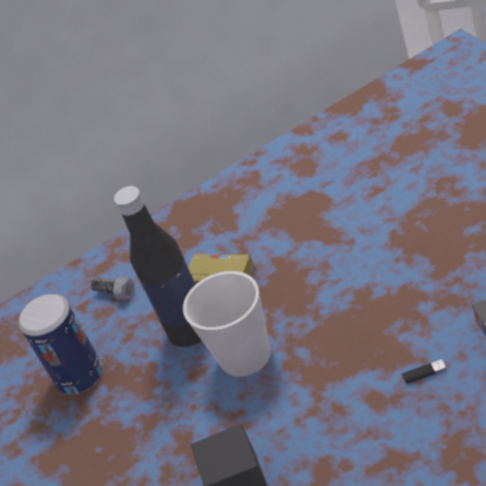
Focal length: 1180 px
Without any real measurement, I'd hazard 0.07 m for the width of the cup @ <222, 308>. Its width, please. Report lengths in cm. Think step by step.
Depth ~ 134.6 cm
Edge pixels: (205, 343), (260, 303)
Size in the image = sqrt((260 - 205)**2 + (343 - 303)**2) = 68 px
Physical size = depth * size in the image / focal length = 134.6 * 68 / 1180 = 7.8 cm
